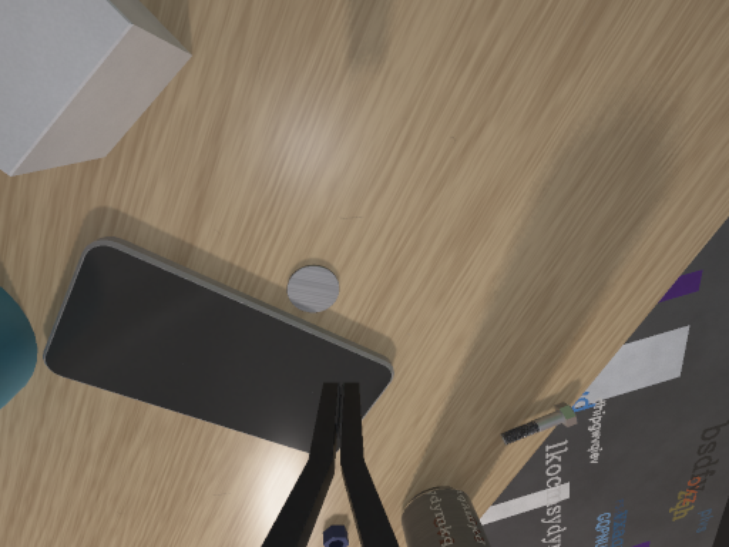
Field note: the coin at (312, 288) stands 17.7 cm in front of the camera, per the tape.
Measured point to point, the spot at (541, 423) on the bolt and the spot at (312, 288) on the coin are 17.5 cm apart.
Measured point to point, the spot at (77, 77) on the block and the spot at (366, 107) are 9.6 cm apart.
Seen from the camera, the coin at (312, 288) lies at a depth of 17.7 cm.
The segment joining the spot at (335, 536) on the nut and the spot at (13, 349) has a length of 21.8 cm.
